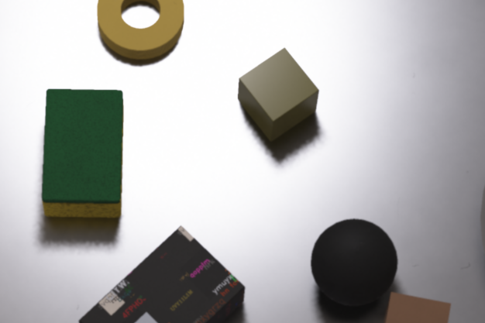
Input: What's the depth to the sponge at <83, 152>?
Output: 1.76 m
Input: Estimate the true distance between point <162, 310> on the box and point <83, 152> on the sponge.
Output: 0.14 m
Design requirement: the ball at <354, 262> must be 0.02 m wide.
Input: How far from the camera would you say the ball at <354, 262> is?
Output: 1.71 m
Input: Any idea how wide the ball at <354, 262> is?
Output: 0.07 m
